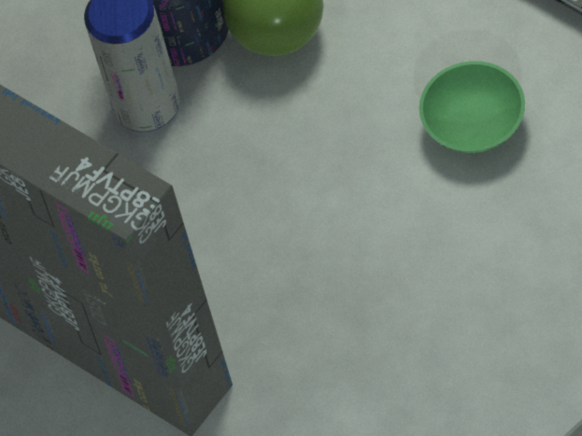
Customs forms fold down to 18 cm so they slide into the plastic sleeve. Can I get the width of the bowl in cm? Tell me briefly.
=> About 8 cm across.
